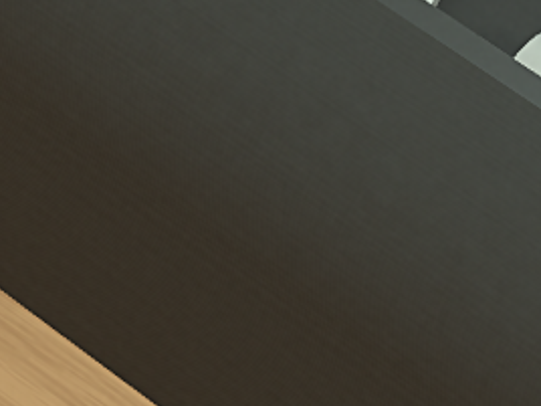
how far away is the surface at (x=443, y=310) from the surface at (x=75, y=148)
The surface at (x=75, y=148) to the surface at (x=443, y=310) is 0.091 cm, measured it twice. 0.091 cm can't be right. It looks like about 0.091m.
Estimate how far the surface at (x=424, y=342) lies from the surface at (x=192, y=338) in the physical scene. around 0.076m
